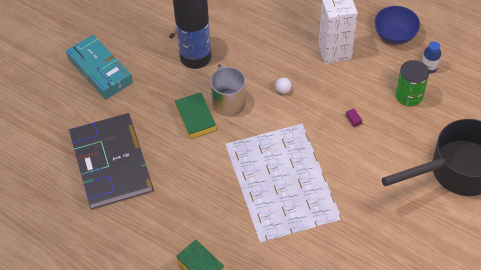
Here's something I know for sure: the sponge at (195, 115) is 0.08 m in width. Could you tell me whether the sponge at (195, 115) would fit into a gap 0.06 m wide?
no
